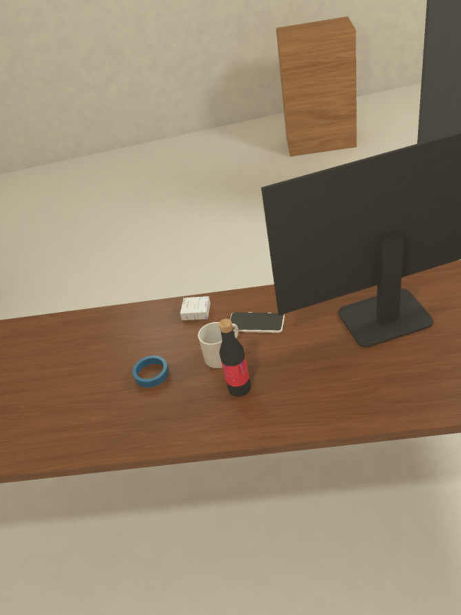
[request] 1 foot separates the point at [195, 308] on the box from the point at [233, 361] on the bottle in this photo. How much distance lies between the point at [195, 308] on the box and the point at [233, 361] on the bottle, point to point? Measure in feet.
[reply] 1 foot
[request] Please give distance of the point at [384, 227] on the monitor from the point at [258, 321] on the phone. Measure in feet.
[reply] 1.2 feet
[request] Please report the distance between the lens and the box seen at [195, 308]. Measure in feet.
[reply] 4.6 feet
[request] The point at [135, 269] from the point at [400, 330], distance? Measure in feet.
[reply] 4.8 feet
